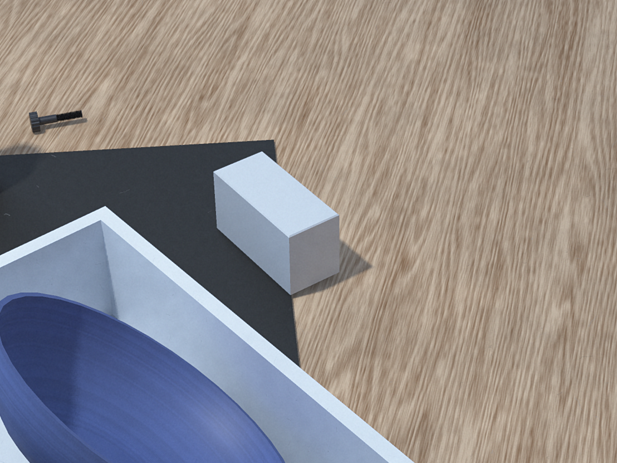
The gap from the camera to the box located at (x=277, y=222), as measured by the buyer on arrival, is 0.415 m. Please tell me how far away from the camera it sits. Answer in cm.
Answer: 41.5 cm from the camera.
